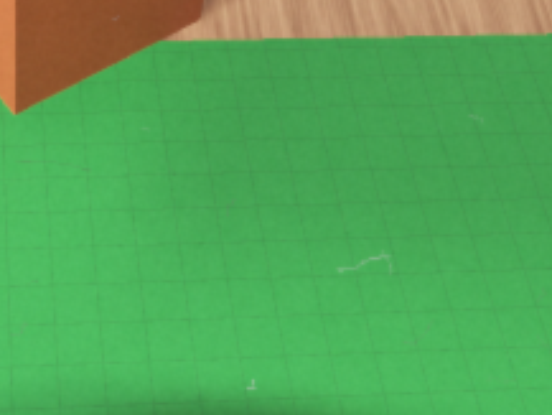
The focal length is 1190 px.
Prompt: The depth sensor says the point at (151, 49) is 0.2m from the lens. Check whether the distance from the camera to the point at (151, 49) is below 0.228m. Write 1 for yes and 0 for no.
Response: 1

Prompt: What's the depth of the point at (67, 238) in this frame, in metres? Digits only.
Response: 0.176

